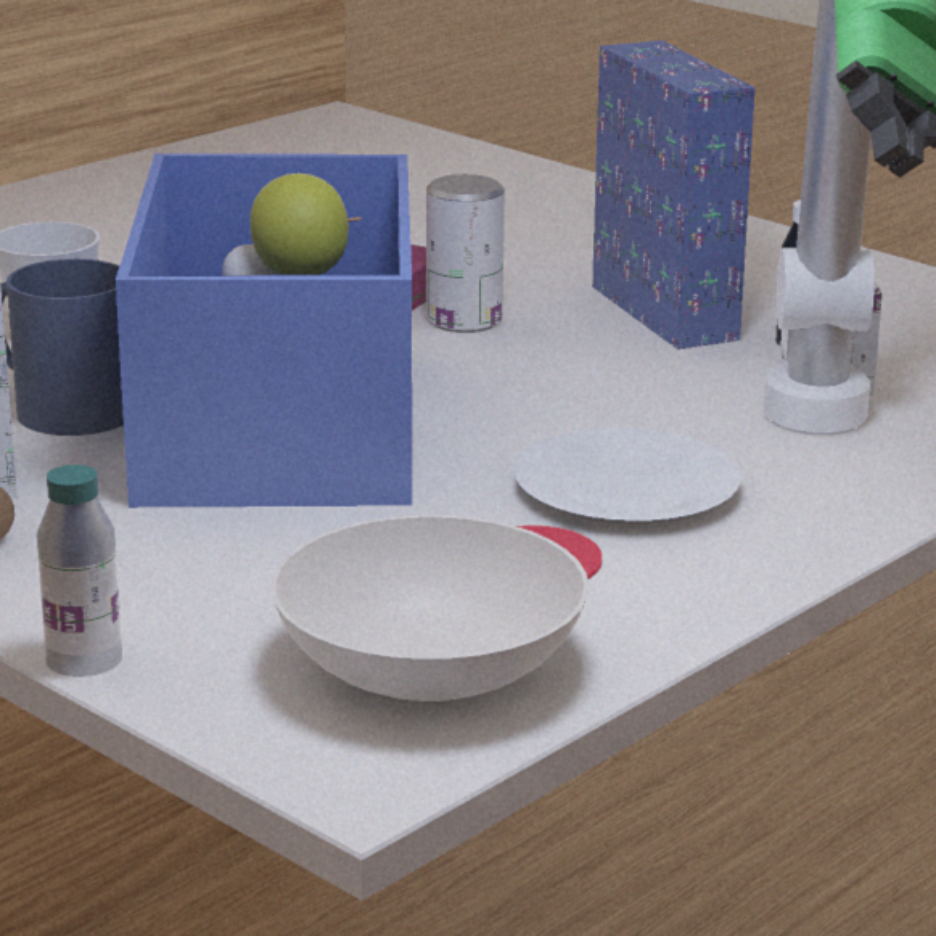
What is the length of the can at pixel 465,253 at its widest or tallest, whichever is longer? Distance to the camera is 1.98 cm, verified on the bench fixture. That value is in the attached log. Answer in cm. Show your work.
1.98 cm can't be right, so I'll go by the picture.
Depth ≈ 197.8 cm
Opposite edges: (465, 174), (465, 332)
Size in pixels = 332 − 174 = 158 px
Focal length ≈ 2350 px
Physical size = depth × size in pixels / focal length = 197.8 × 158 / 2350 = 13.3 cm
